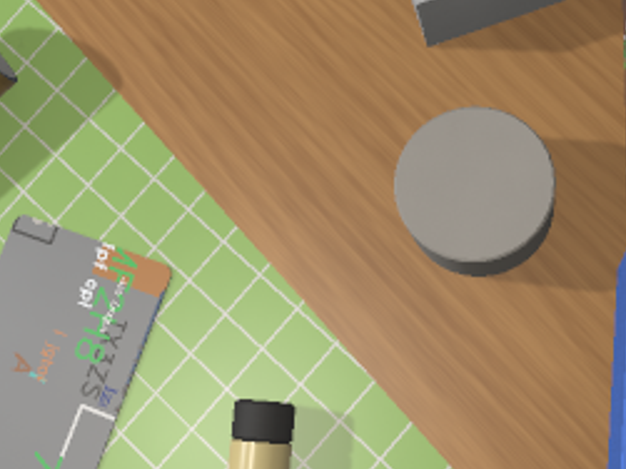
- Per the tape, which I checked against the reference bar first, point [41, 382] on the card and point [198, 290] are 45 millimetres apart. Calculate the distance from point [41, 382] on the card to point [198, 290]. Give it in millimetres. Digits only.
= 45
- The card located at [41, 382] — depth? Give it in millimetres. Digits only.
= 254
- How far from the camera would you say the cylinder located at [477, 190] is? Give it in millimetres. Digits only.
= 220
